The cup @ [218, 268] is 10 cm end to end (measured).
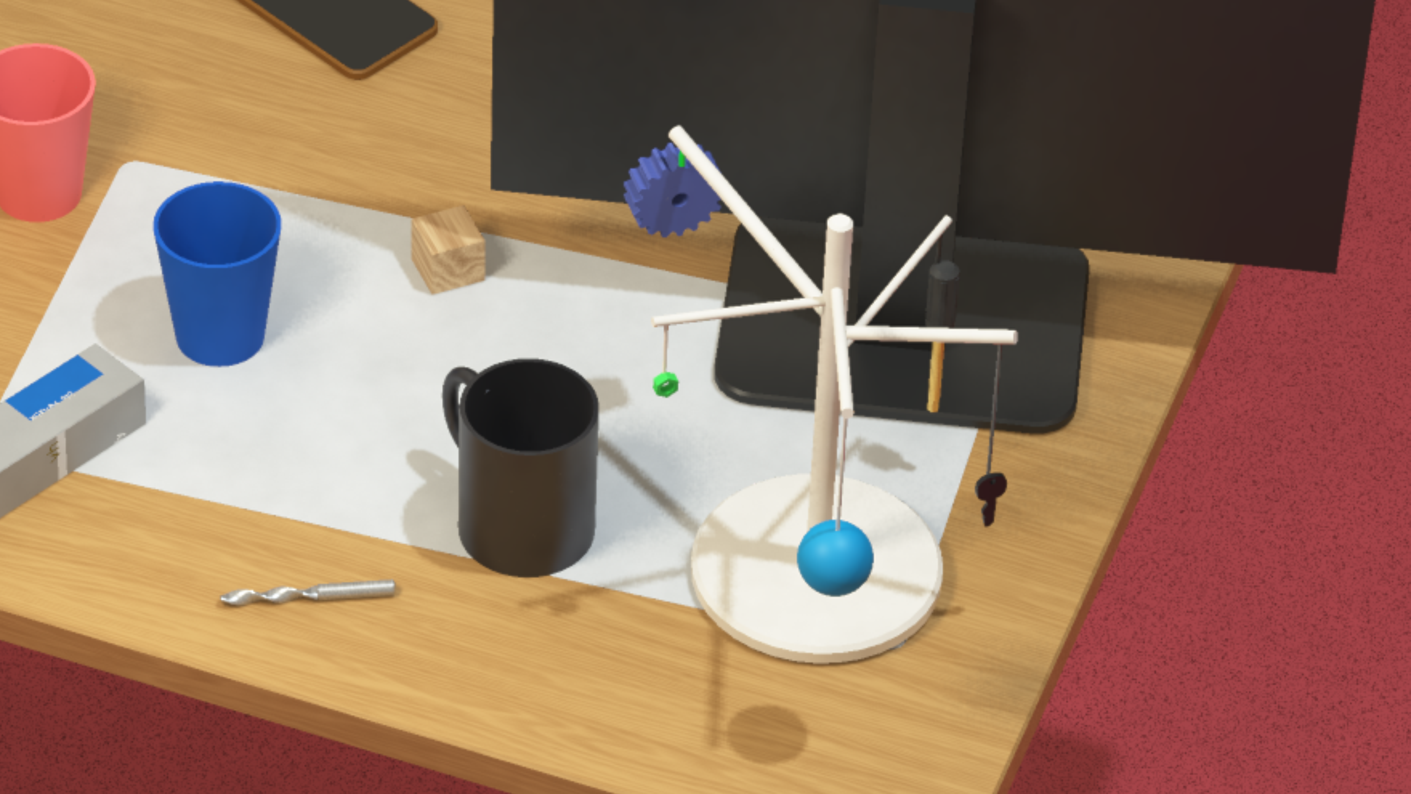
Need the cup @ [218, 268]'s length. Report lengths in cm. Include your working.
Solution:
Physical size = 10.0 cm (your figure)
No estimate is needed, so the answer is 10.0 cm.
